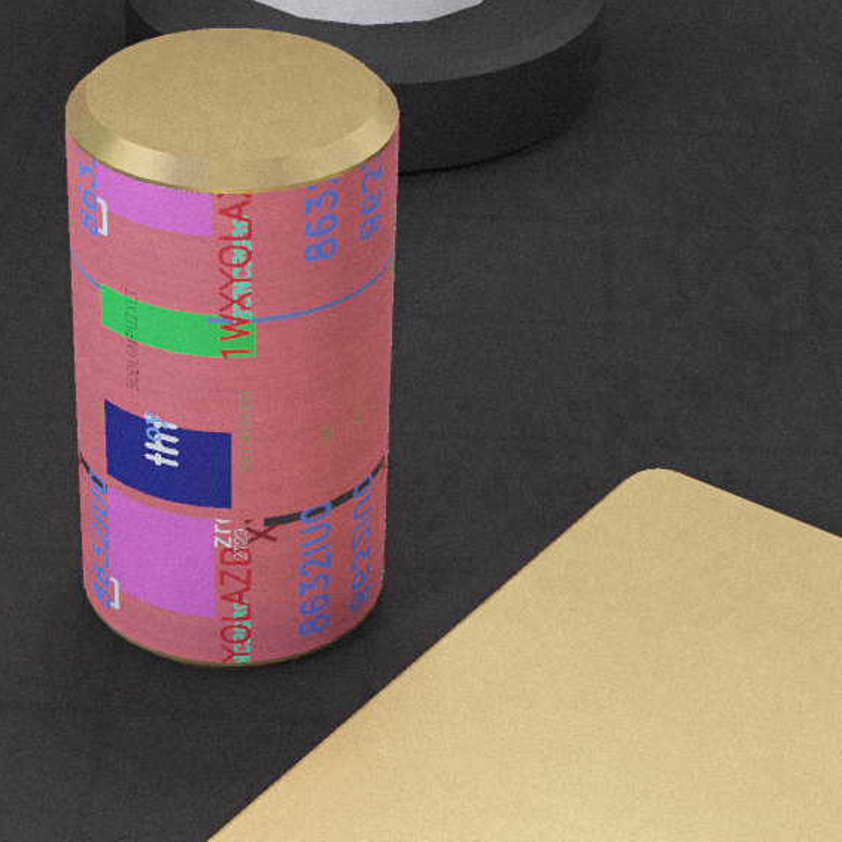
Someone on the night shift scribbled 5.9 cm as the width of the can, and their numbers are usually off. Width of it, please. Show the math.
Distance from the camera ~ 55.5 cm
Edge pixels: (75, 348), (391, 348)
Span in the image = 391 - 75 = 316 px
Focal length ~ 2730 px
True span = distance from the camera * span in the image / focal length = 55.5 * 316 / 2730 = 6.4 cm
